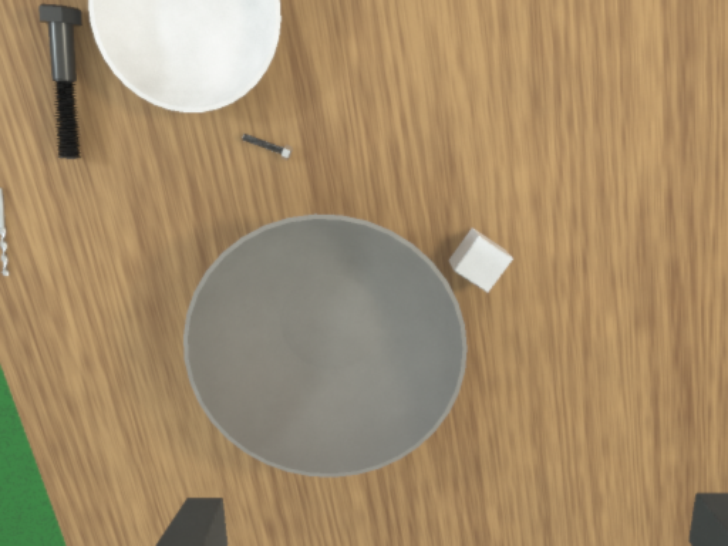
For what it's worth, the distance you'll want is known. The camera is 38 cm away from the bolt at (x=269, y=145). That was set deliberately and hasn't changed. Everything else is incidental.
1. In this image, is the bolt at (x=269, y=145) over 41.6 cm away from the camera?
no
